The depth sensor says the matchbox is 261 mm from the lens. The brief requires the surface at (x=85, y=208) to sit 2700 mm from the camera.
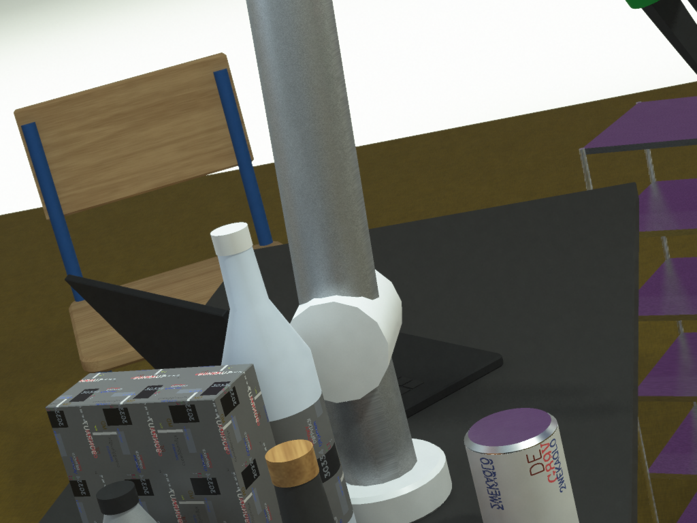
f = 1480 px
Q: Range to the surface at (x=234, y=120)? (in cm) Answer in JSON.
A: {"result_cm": 288.8}
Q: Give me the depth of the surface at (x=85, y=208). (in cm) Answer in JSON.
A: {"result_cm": 287.3}
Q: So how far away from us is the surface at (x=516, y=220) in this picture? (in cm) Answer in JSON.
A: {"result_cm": 205.7}
